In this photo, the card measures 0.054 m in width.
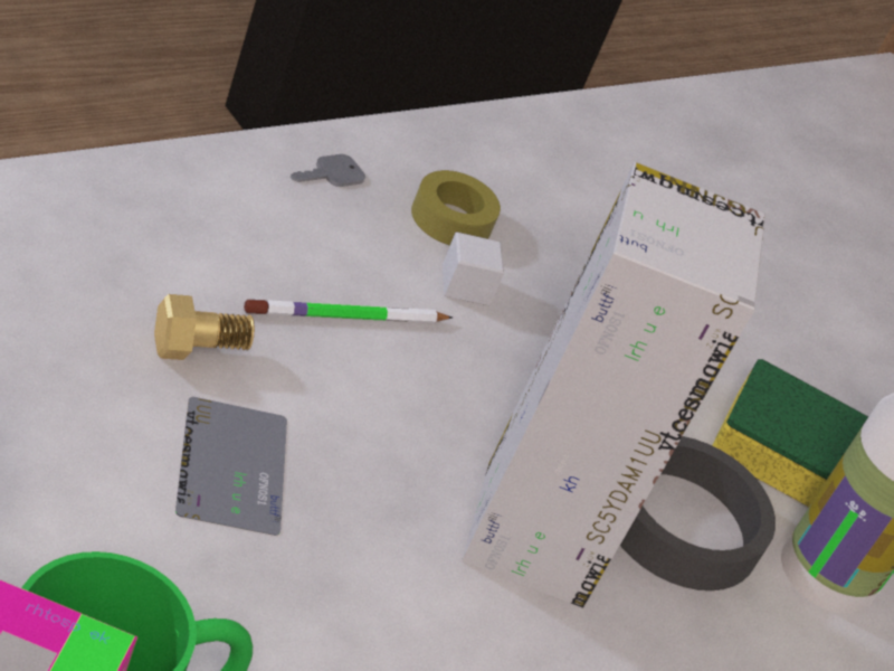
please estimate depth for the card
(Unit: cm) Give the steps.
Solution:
True size ~ 5.4 cm (given)
Opposite edges: (181, 459), (283, 472)
Size in pixels = sqrt((283 - 181)**2 + (472 - 459)**2) = 103 px
Focal length ~ 1810 px
Distance from the camera = focal length * true size / size in pixels = 1810 * 5.4 / 103 = 94.9 cm
